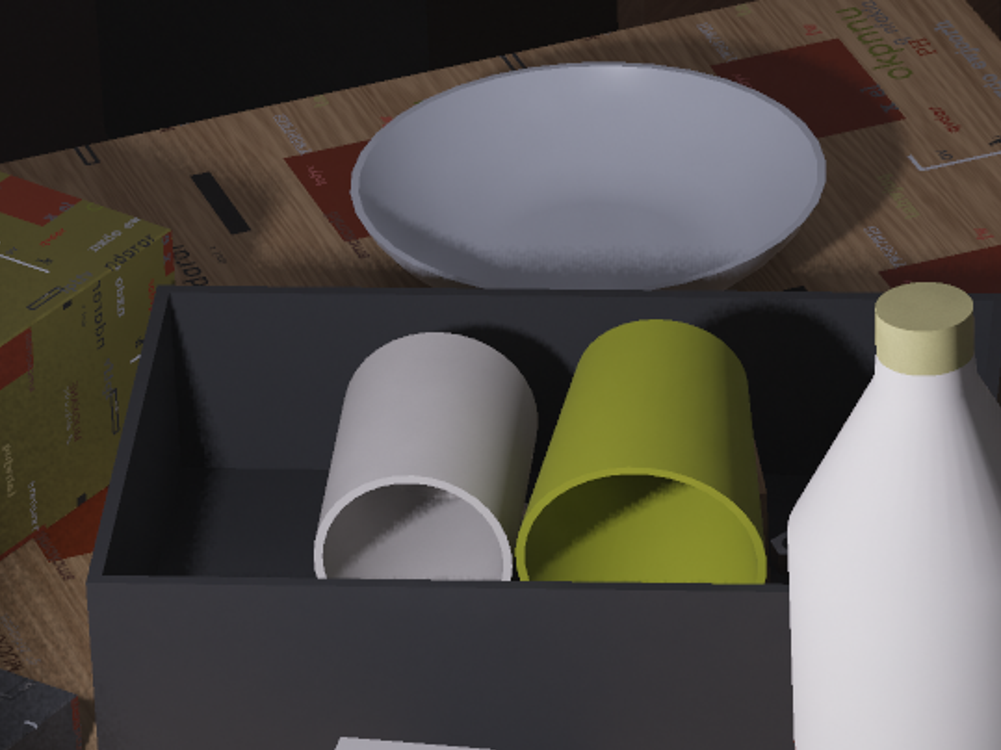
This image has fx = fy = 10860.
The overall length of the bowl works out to 0.17m.
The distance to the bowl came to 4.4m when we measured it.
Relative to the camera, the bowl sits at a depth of 4.4m.
